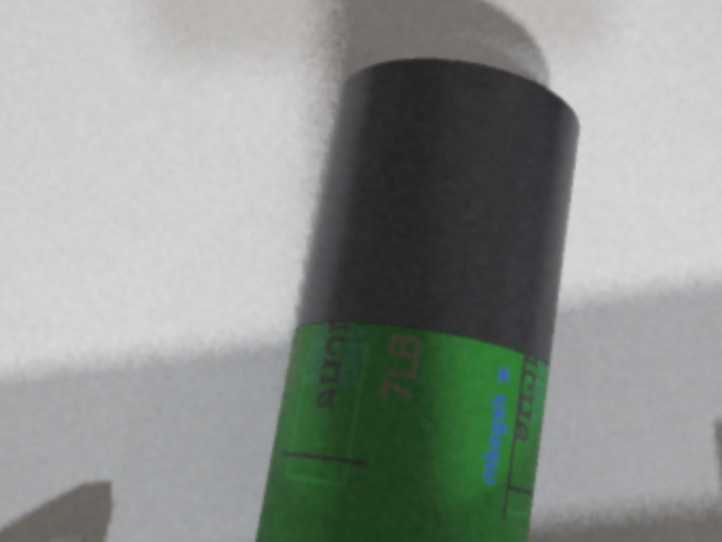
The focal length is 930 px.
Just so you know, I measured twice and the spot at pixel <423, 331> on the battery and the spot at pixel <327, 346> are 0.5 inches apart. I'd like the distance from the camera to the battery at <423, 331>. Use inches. 4.4 inches.
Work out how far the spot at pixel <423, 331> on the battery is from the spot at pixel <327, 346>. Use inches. 0.5 inches.
